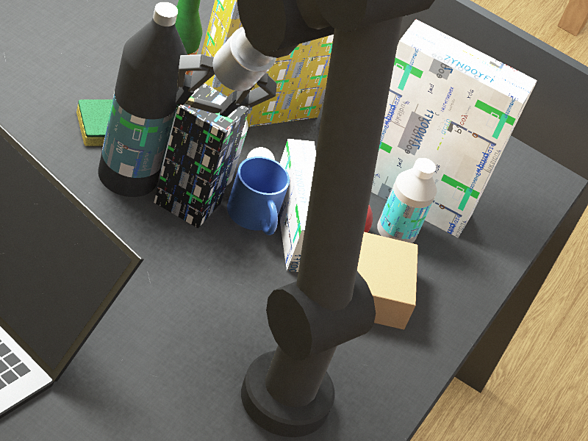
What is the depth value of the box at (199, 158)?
1.98 meters
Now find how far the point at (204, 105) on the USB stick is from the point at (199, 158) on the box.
0.15 meters
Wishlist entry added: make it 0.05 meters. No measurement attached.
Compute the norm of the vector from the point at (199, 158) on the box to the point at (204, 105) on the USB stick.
0.15 meters
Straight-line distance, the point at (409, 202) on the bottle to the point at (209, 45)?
0.37 meters
